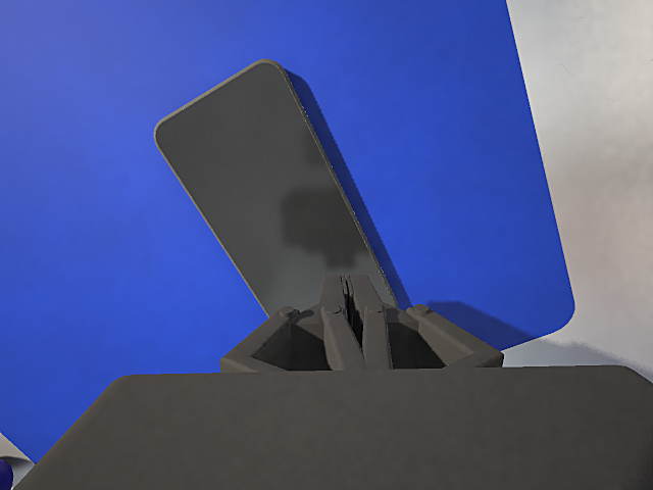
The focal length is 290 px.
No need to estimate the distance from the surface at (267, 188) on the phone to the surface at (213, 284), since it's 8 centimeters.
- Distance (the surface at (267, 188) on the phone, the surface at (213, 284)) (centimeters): 8
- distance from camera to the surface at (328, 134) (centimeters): 17
